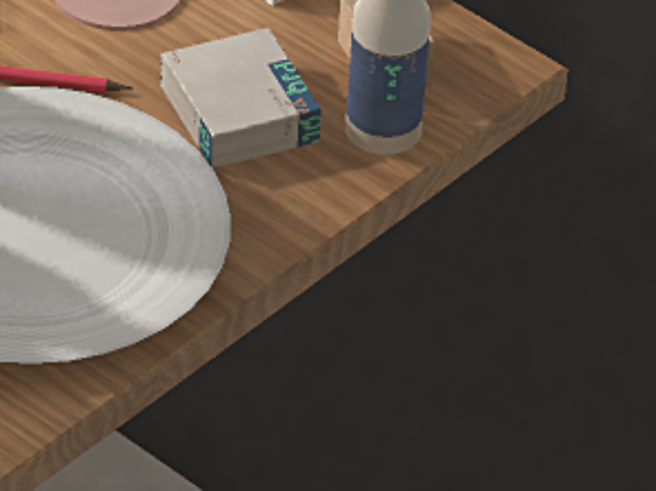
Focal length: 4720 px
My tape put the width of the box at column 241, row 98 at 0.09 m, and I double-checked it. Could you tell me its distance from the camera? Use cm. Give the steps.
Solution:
Actual size ≈ 9.0 cm (as stated)
Edge pixels: (179, 112), (300, 82)
Size in pixels = sqrt((300 - 179)^2 + (112 - 82)^2) = 125 px
Depth = focal length * actual size / size in pixels = 4720 * 9.0 / 125 = 339.8 cm
